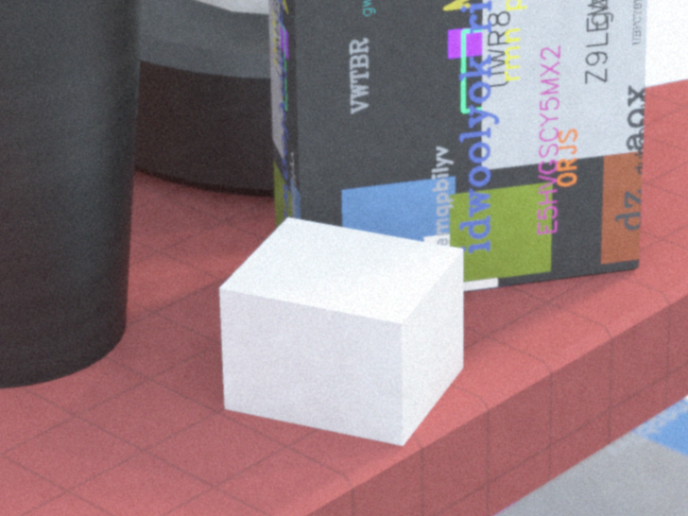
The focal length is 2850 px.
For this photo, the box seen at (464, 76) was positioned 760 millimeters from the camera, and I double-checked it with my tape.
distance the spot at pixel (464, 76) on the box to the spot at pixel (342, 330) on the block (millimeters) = 88
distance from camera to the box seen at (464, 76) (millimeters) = 760
